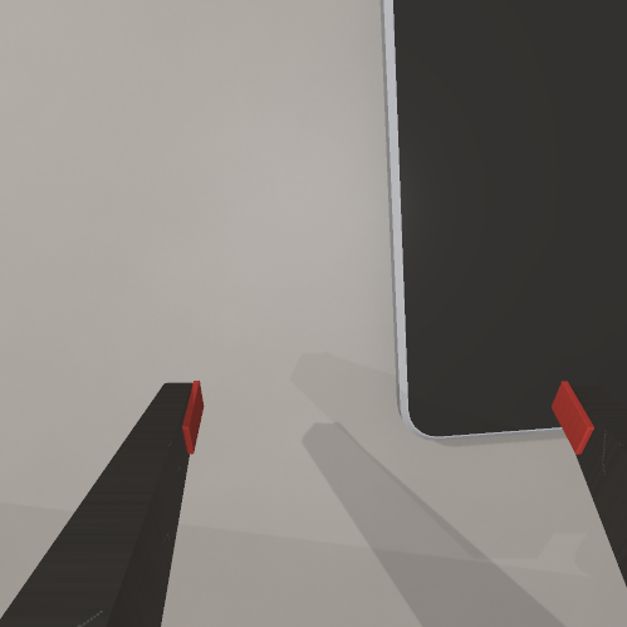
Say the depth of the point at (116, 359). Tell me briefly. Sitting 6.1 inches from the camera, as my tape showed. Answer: Depth: 6.1 inches.
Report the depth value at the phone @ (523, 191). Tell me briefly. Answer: Depth: 5.6 inches.
